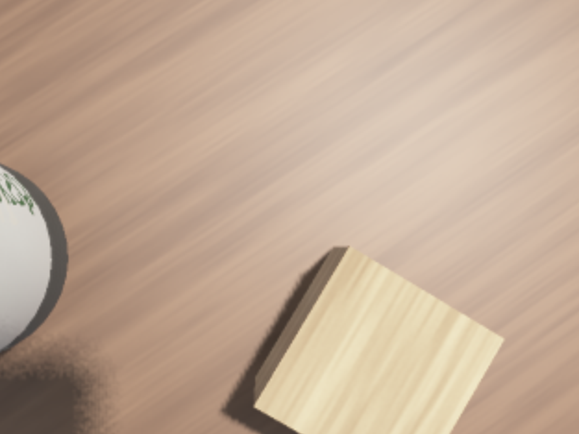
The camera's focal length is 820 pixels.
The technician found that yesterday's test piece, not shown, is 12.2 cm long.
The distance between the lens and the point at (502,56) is 18.8 cm.
